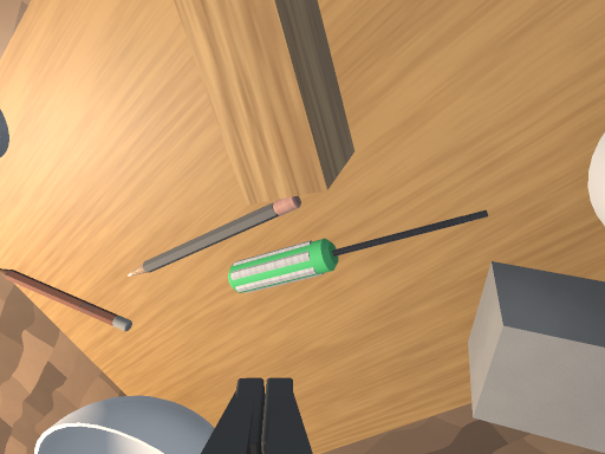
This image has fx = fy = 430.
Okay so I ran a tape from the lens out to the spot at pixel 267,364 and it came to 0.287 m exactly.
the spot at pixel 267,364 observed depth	0.287 m
